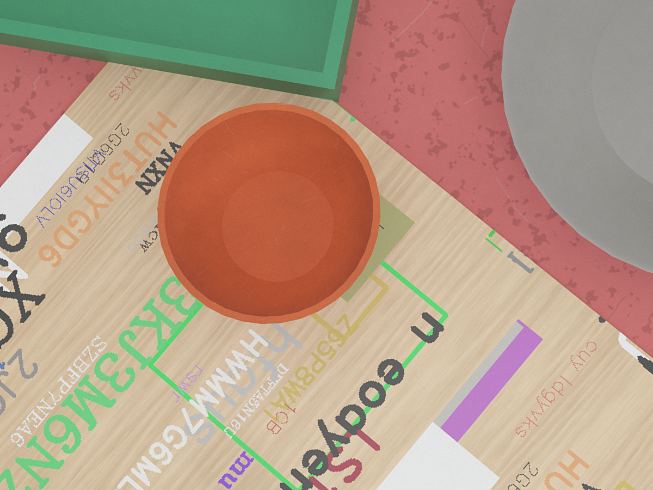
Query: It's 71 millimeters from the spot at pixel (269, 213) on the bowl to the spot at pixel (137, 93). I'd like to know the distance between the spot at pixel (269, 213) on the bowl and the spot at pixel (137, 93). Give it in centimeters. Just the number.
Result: 7.1
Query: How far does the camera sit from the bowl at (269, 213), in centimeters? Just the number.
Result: 69.9
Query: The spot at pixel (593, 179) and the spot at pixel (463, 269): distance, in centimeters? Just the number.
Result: 5.9
